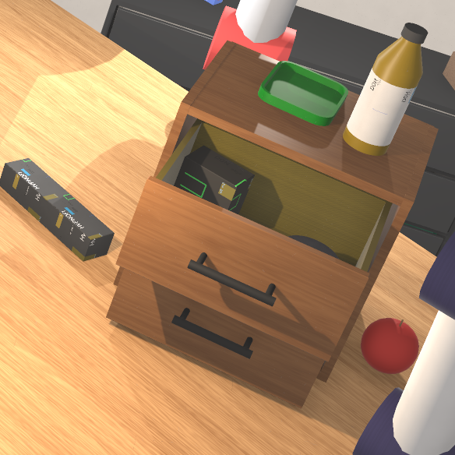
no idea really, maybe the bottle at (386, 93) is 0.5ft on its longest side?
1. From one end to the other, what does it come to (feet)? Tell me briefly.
The longest visible dimension of the bottle at (386, 93) is 0.6ft.
